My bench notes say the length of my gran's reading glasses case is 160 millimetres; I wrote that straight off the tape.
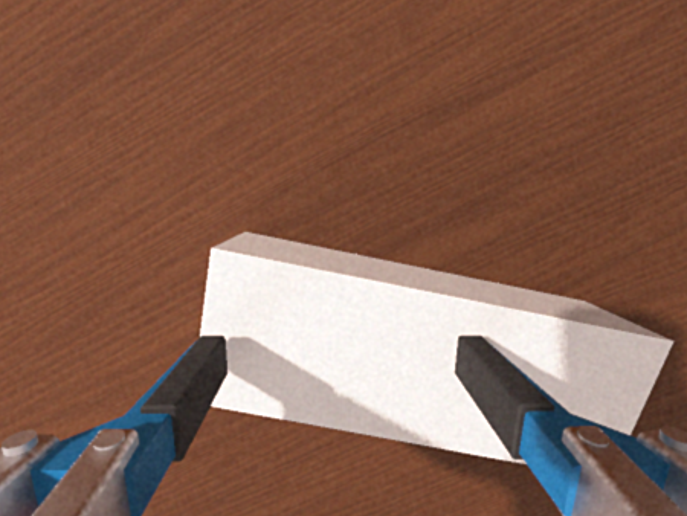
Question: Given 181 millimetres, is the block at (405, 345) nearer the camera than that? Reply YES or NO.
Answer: YES

